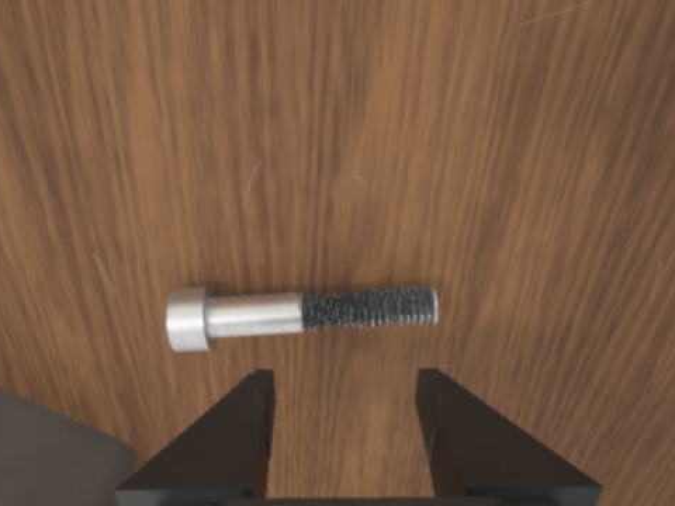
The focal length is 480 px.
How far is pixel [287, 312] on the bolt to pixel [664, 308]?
15.9 cm
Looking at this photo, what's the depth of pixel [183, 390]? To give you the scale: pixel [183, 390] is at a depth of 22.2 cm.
22.2 cm
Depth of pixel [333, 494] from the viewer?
27.2 cm
